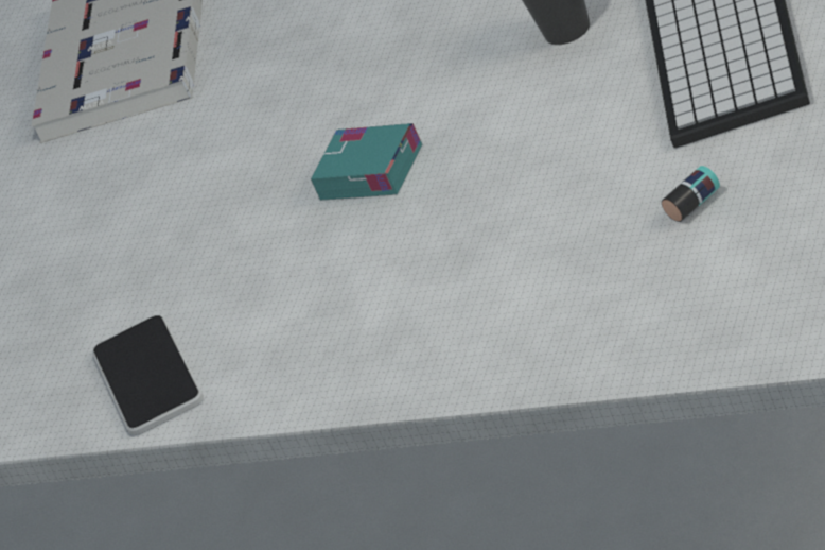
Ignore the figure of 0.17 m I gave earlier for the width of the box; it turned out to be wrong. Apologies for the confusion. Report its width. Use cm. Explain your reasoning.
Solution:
Distance from the camera ≈ 367.1 cm
Opposite edges: (317, 165), (414, 158)
Size in the image = √((414 - 317)² + (165 - 158)²) = 97 px
Focal length ≈ 3880 px
Physical size = distance from the camera · size in the image / focal length = 367.1 · 97 / 3880 = 9.2 cm
